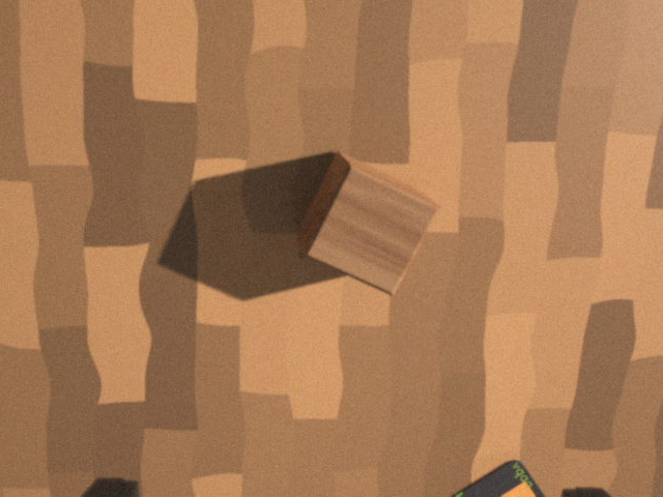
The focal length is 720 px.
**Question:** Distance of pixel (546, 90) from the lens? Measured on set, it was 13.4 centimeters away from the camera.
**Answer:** 13.4 centimeters

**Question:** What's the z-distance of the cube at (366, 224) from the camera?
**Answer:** around 11.9 centimeters

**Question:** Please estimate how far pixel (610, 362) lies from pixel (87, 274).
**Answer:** around 10.5 centimeters

